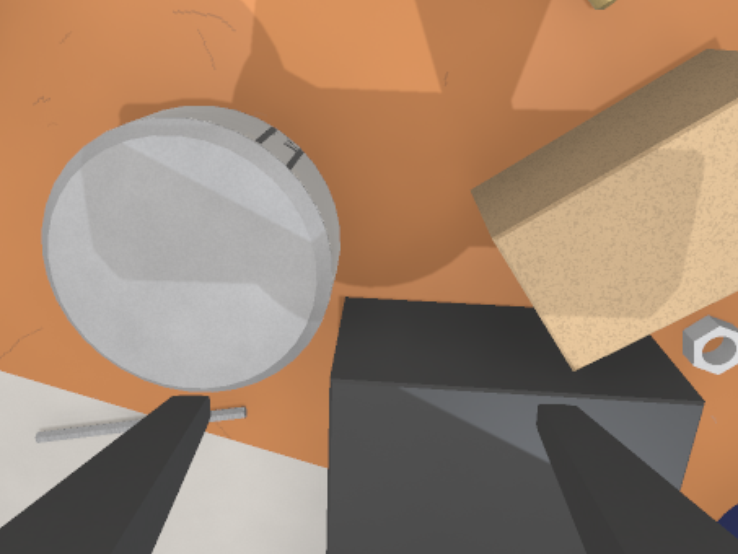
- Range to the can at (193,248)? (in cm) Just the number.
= 16.9
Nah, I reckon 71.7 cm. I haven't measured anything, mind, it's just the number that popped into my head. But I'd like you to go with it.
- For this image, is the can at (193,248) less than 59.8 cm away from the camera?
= yep
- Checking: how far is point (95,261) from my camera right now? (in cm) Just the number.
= 17.2
